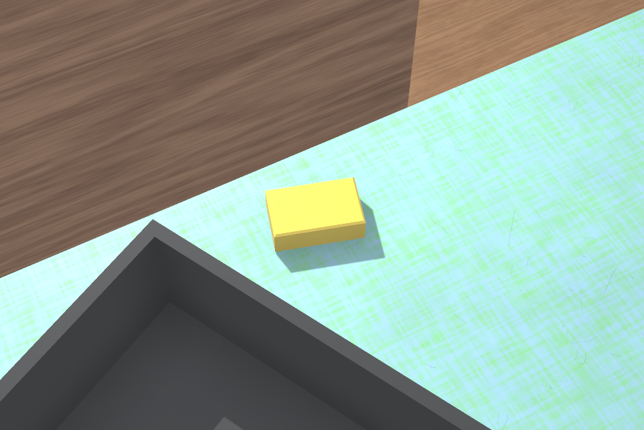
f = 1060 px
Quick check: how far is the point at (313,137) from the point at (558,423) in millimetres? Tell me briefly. The straight-line distance between the point at (313,137) and the point at (558,423) is 716 millimeters.
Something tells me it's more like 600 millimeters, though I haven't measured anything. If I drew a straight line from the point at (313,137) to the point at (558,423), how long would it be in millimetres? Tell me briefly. From the point at (313,137) to the point at (558,423) it is 716 millimeters.
